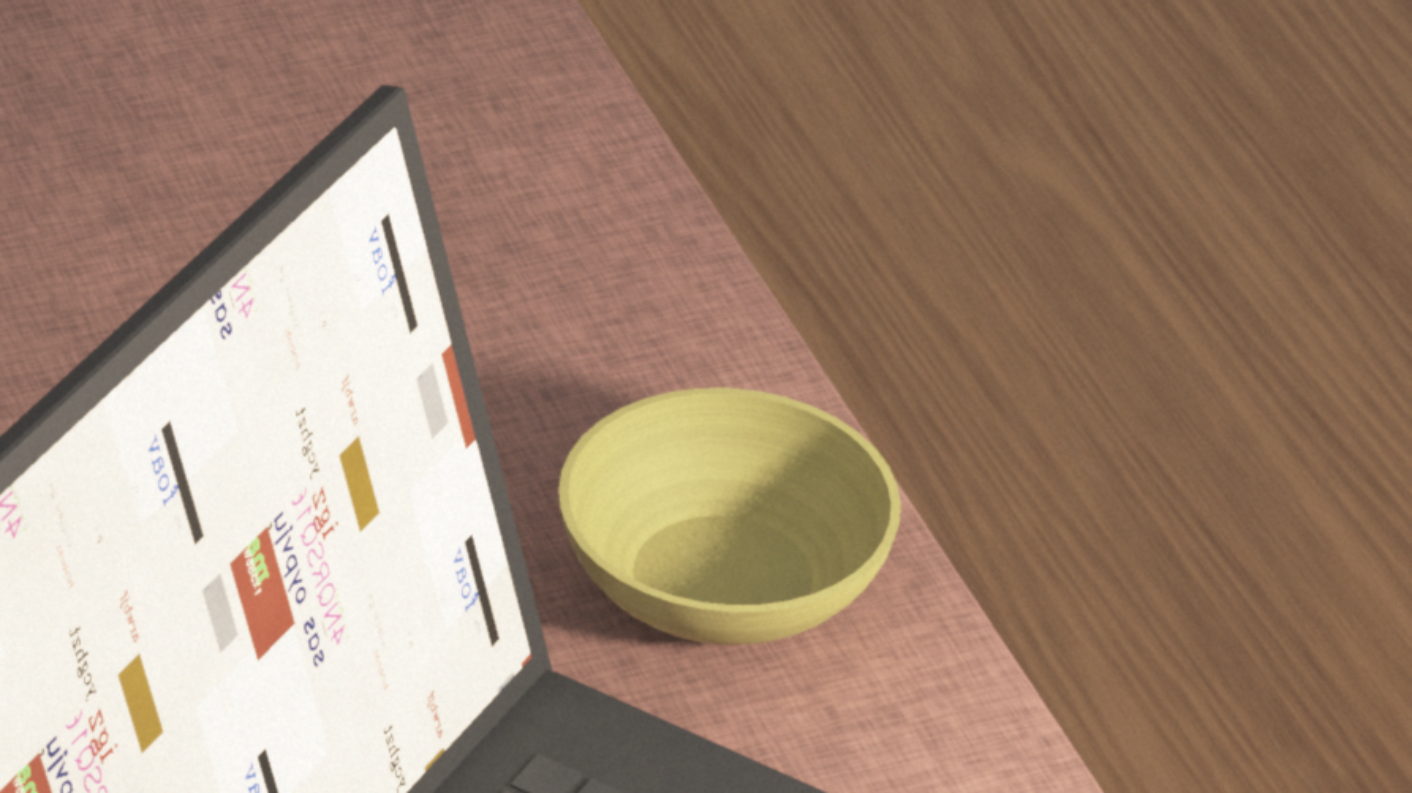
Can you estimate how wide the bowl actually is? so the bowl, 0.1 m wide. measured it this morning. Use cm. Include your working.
Real size ≈ 10.0 cm, as given
No estimate is needed, so the answer is 10.0 cm.
